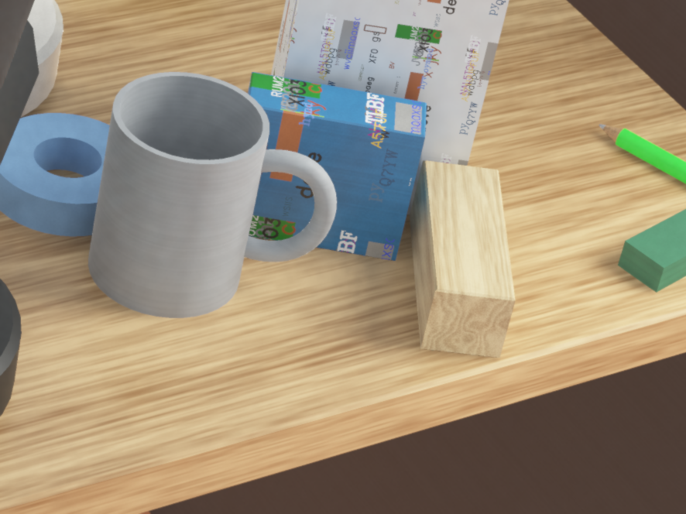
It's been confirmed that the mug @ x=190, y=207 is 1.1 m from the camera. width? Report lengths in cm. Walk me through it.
Distance = 110.0 cm, as given
Edges: (101, 182), (333, 220)
Apparent size = sqrt((333 - 101)^2 + (220 - 182)^2) = 235 px
Focal length: about 2800 px
Real size = distance * apparent size / focal length = 110.0 * 235 / 2800 = 9.2 cm
